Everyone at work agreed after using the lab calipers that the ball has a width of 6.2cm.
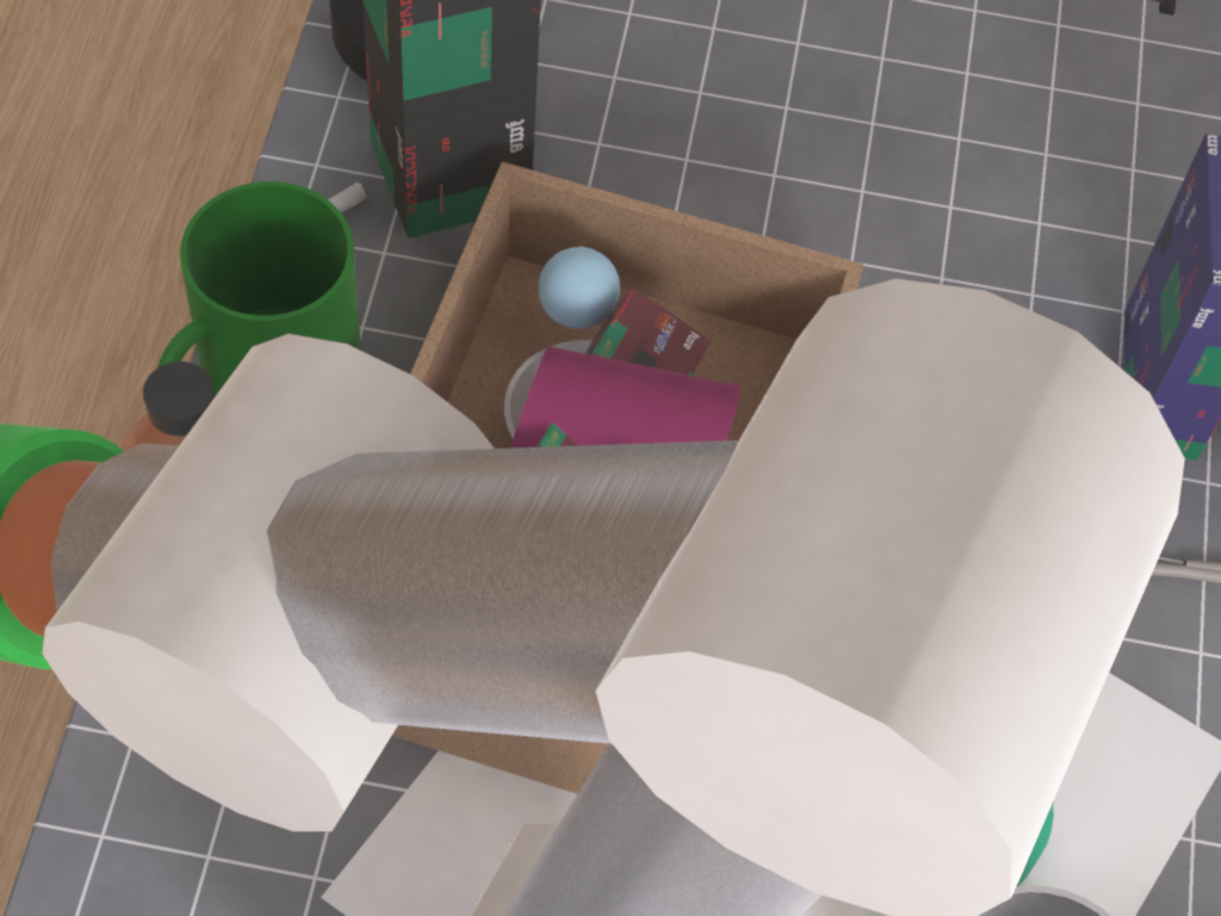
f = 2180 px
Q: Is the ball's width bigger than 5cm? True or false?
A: true
